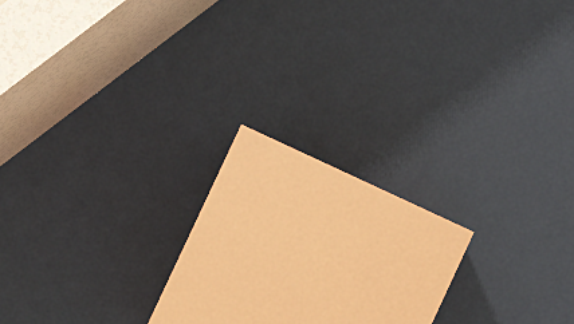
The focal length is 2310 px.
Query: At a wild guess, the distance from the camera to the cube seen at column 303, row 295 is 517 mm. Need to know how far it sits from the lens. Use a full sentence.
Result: The cube seen at column 303, row 295 sits 443 mm from the camera.
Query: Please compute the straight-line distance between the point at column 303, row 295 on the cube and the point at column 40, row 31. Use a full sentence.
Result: The direct distance between the point at column 303, row 295 on the cube and the point at column 40, row 31 works out to 72 mm.
